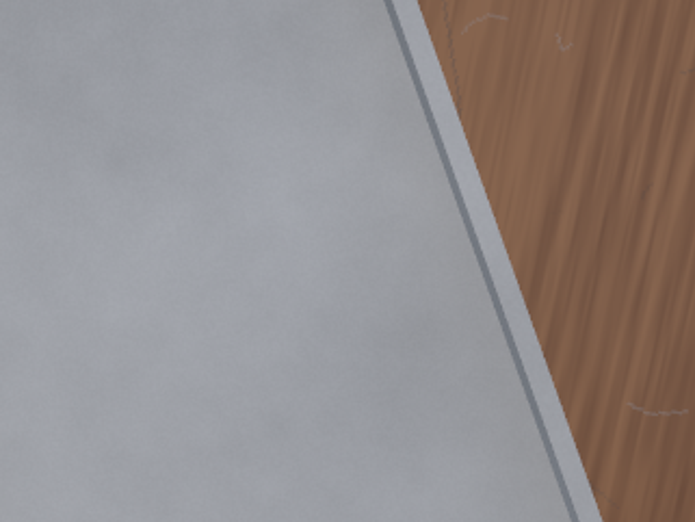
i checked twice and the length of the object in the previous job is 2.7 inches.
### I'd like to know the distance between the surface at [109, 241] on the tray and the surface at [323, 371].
2.4 inches

